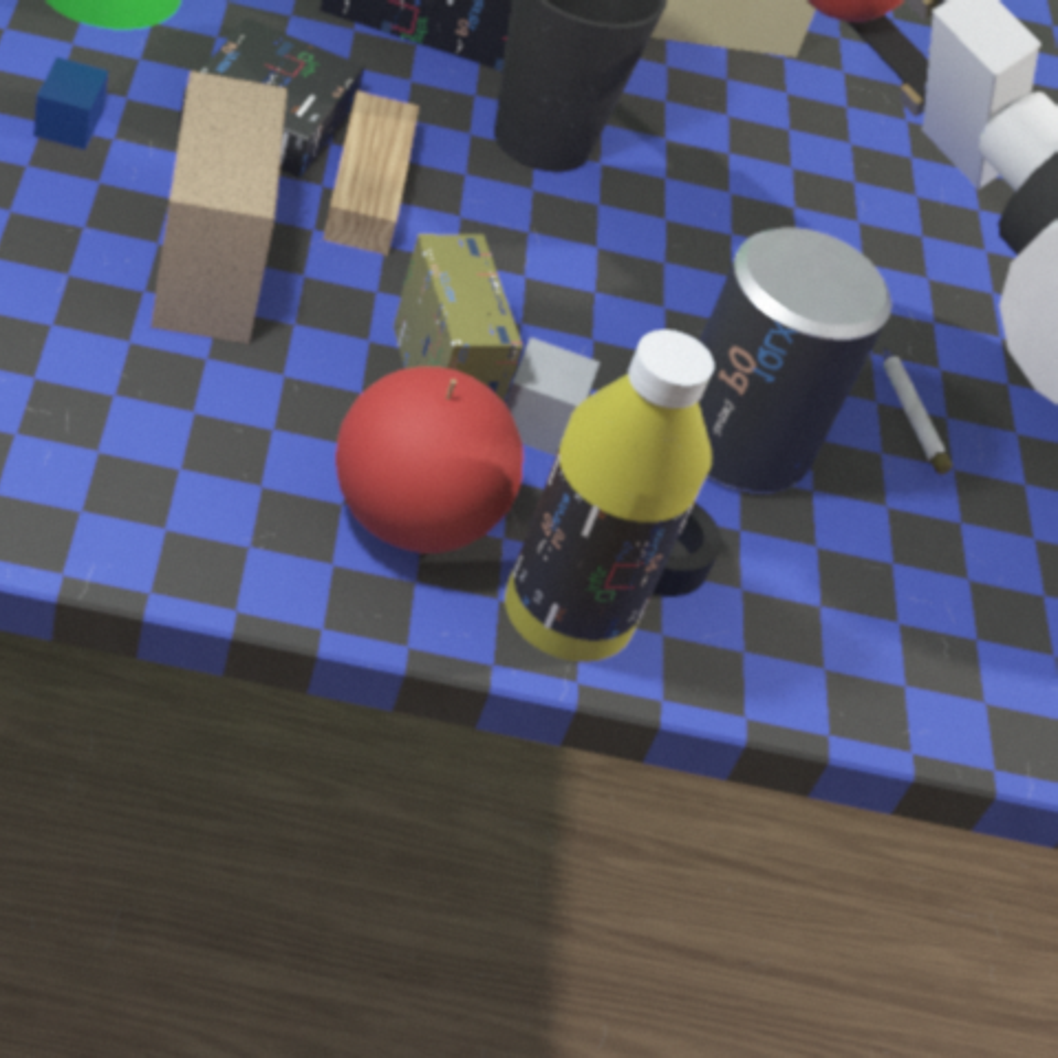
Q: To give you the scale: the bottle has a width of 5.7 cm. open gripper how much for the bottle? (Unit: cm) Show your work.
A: Physical size = 5.7 cm (as stated)
There's nothing to calculate: the width is 5.7 cm.
